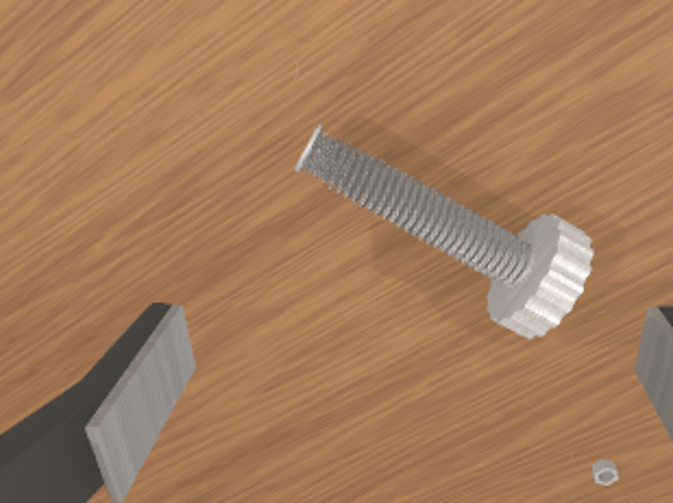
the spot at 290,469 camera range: 25 cm
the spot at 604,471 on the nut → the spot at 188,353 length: 19 cm
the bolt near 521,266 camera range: 17 cm
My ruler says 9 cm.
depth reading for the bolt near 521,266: 9 cm
